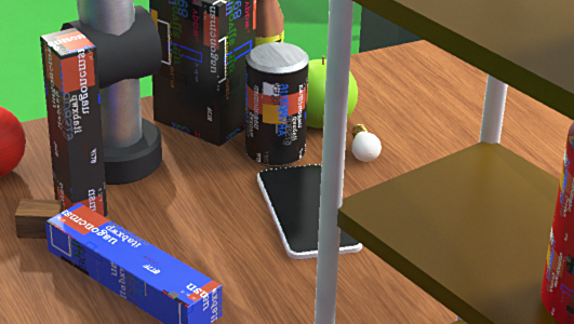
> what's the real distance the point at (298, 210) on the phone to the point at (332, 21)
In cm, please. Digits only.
44.4
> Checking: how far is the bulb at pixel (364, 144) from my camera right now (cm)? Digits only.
133.7
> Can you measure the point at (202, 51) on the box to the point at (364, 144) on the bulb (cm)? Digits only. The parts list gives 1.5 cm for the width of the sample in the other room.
20.1
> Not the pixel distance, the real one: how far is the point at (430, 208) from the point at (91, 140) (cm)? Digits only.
41
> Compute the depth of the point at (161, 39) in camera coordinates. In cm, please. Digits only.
135.5
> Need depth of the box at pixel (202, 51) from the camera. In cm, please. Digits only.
132.5
